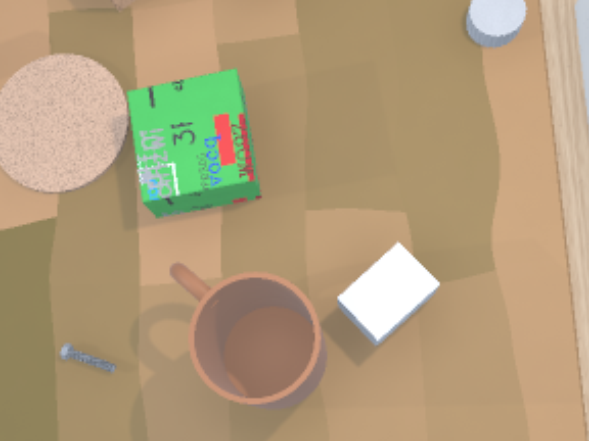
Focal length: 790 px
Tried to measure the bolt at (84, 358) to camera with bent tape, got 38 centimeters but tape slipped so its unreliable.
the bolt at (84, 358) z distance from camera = 49.7 centimeters
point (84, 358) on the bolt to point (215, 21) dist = 24.6 centimeters
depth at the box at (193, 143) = 49.5 centimeters
